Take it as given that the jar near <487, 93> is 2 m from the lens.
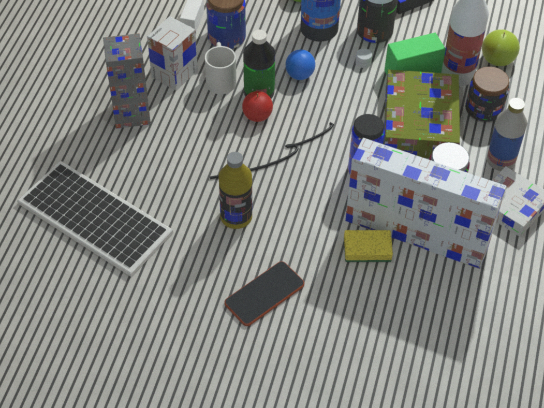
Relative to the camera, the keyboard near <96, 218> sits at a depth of 1.9 m.
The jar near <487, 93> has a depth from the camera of 2 m.
